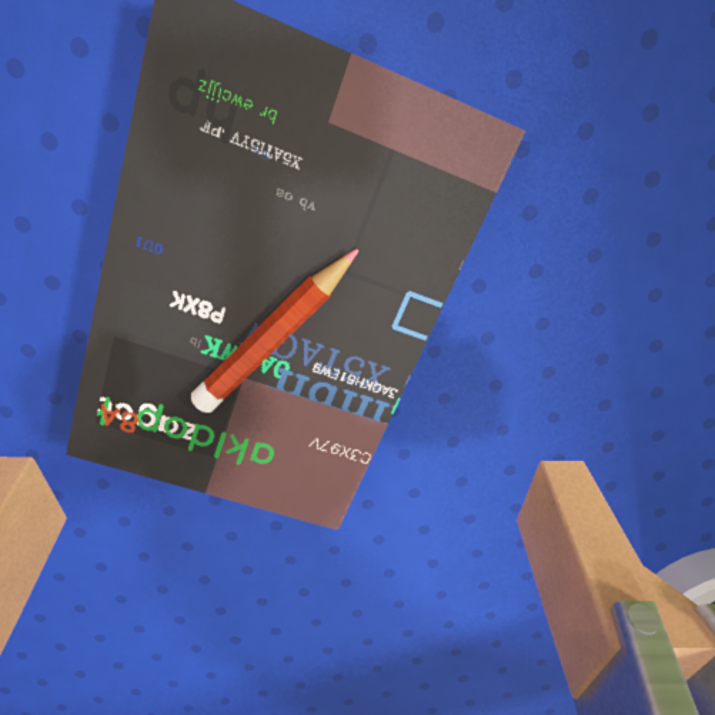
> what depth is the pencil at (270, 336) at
The depth is 18.6 centimeters.
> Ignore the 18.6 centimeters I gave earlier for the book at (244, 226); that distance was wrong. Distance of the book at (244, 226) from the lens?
The depth is 18 centimeters.
